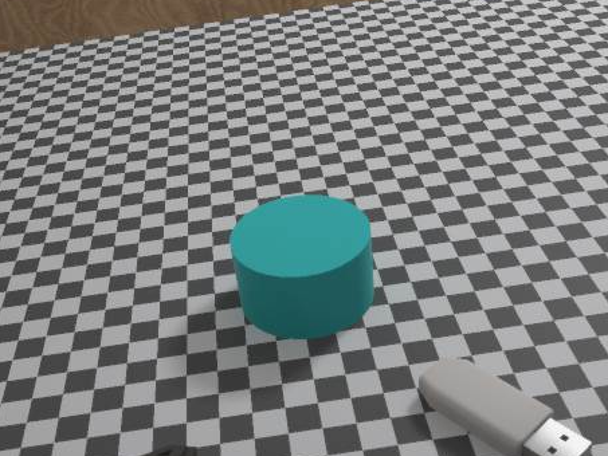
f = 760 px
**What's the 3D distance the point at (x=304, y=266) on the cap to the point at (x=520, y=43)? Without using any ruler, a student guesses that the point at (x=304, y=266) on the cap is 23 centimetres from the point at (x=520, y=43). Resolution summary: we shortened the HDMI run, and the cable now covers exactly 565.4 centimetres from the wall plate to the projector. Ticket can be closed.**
approx. 23.9 centimetres

